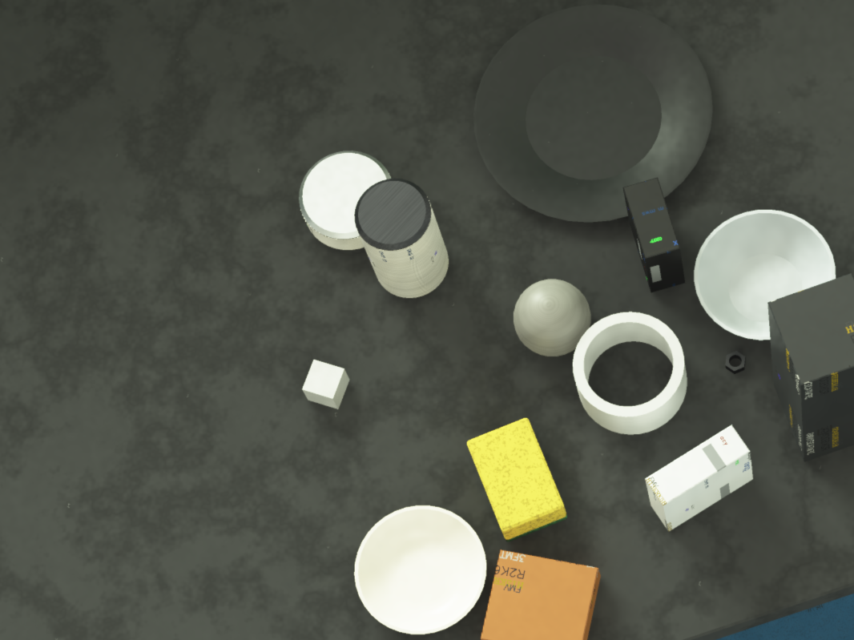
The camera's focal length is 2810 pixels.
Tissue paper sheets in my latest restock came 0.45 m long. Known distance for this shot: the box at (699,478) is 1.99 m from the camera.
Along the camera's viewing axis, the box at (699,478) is 1.99 m out.
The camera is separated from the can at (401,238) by 2.05 m.
